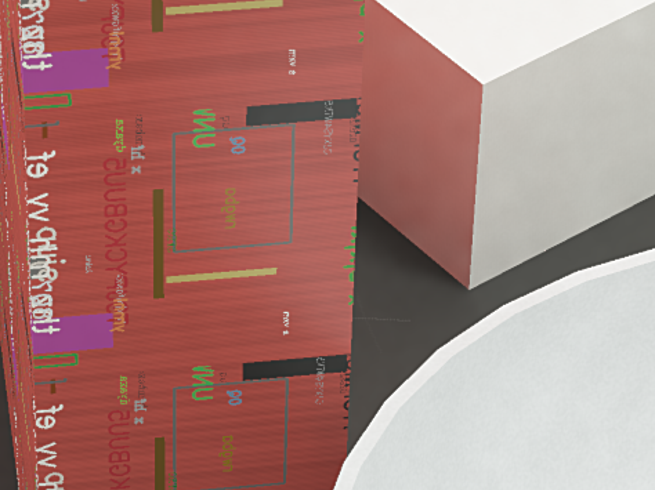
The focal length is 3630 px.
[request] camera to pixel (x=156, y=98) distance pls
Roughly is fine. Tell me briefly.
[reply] Its depth is about 60 cm.
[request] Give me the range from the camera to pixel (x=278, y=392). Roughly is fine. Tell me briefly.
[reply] Close to 65 cm.
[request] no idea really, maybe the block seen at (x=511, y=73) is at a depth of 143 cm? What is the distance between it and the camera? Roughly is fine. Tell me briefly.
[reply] Depth: 76 cm.
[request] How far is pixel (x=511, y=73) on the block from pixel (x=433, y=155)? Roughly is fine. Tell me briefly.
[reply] It comes to 3 cm.
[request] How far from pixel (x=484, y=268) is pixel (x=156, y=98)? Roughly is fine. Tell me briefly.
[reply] Roughly 20 cm in a straight line.
